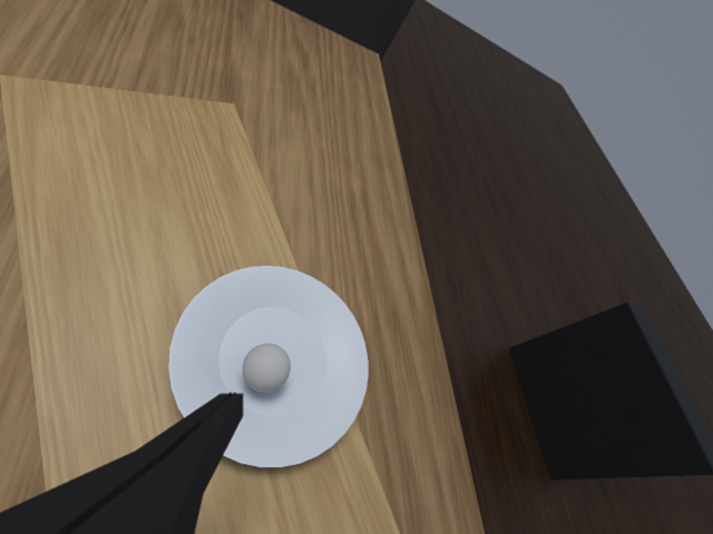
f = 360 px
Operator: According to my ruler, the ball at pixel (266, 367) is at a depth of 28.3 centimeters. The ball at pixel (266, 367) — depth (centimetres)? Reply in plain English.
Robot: The ball at pixel (266, 367) has a depth from the camera of 28.3 centimeters.
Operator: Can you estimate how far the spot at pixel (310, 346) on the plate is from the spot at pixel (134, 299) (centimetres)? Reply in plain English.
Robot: Straight-line distance, the spot at pixel (310, 346) on the plate to the spot at pixel (134, 299): 15.9 centimeters.
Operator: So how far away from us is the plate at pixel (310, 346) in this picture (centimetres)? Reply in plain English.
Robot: Along the camera's viewing axis, the plate at pixel (310, 346) is 35.1 centimeters out.
